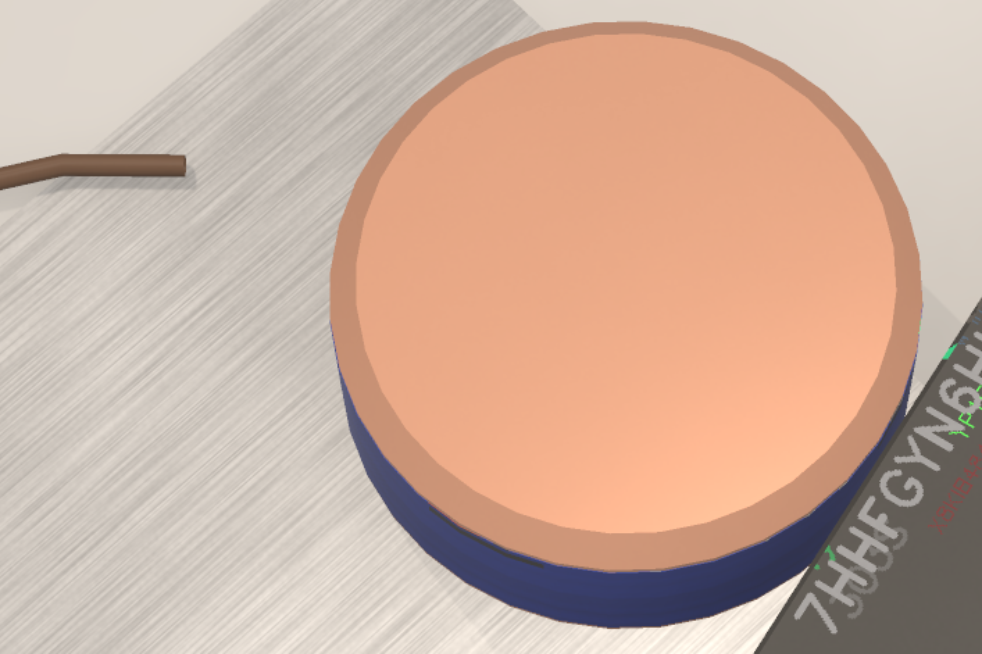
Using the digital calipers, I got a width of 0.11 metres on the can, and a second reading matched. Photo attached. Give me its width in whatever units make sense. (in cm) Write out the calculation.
Physical size ≈ 11.0 cm (given)
Answer: 11.0 cm
